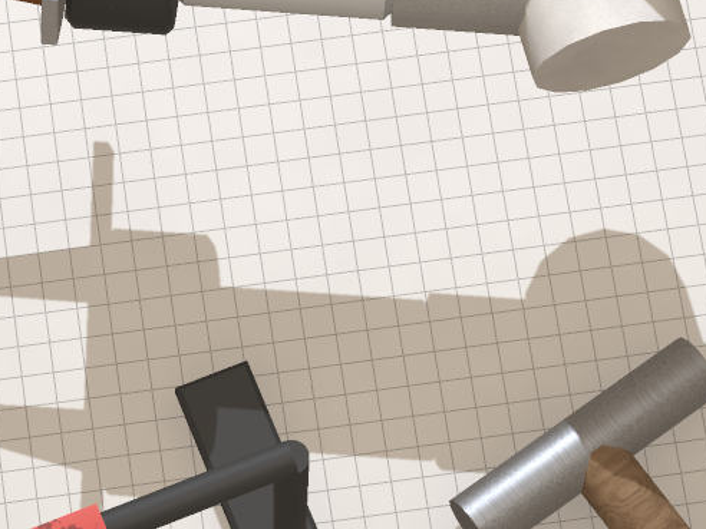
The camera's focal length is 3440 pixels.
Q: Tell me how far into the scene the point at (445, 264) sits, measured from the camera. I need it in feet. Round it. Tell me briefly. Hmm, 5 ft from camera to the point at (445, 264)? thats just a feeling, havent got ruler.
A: 4 ft, roughly.
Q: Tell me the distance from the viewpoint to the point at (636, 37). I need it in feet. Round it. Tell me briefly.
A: About 4 ft from the camera.
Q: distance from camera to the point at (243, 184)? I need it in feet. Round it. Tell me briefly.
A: 4 ft, roughly.
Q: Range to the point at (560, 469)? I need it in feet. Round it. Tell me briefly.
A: Roughly 4 ft.
